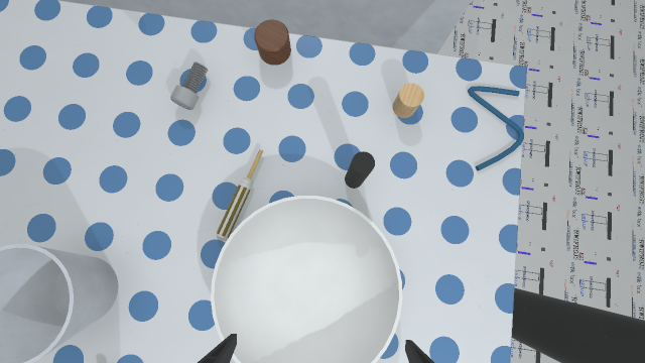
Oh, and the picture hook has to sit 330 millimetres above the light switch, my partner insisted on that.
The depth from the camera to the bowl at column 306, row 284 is 349 millimetres.
